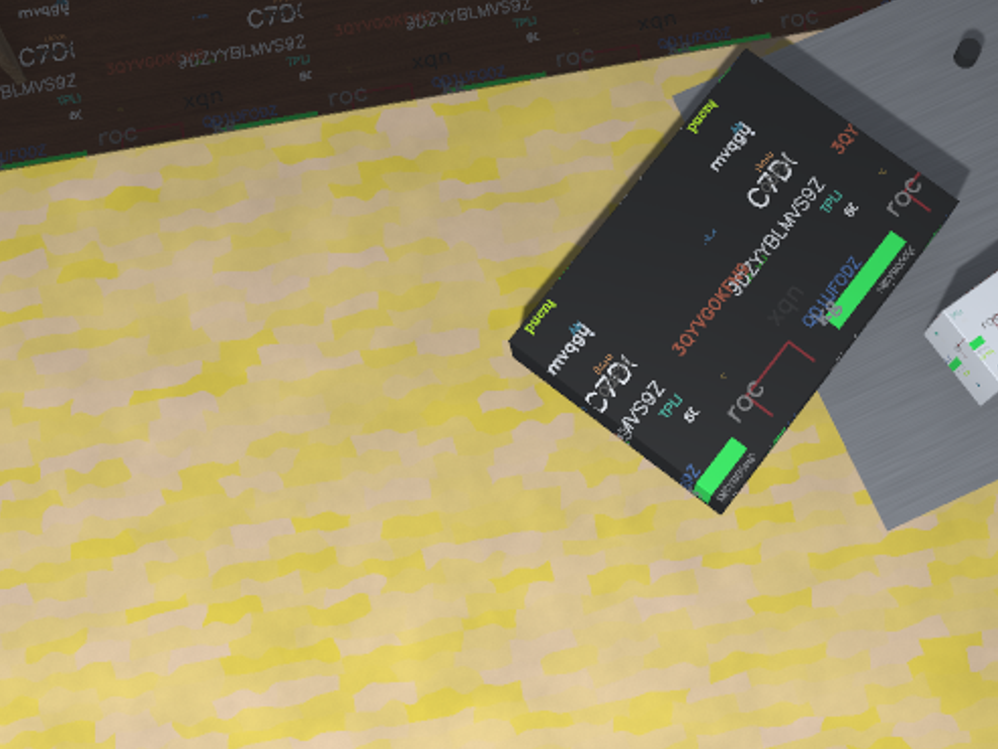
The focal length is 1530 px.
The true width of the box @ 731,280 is 193 millimetres.
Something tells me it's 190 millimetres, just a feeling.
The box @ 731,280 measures 193 millimetres across.
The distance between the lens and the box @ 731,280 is 1101 millimetres.
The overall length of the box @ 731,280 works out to 288 millimetres.
